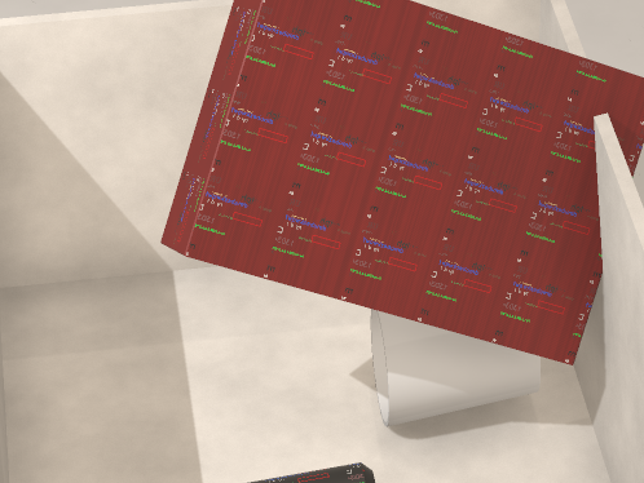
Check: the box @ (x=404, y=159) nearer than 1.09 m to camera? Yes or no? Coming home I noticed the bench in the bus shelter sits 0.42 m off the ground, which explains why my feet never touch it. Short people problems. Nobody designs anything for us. No.
